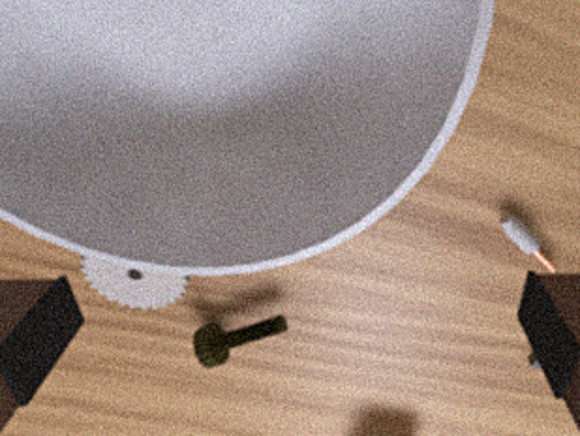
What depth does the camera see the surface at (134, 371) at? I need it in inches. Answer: 9.5 inches.
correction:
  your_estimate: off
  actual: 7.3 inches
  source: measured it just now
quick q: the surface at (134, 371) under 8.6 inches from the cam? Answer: Yes.
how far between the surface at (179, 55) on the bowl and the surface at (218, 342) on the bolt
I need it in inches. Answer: 3.7 inches.
